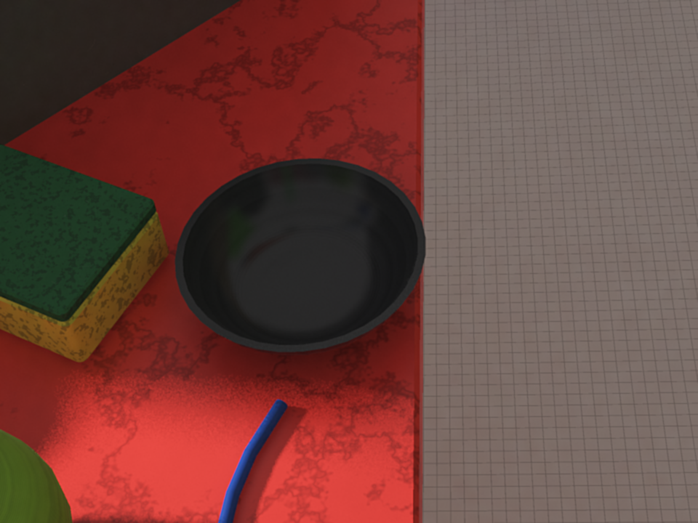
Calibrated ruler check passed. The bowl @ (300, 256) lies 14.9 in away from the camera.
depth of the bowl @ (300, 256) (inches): 14.9
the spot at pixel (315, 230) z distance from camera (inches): 15.1
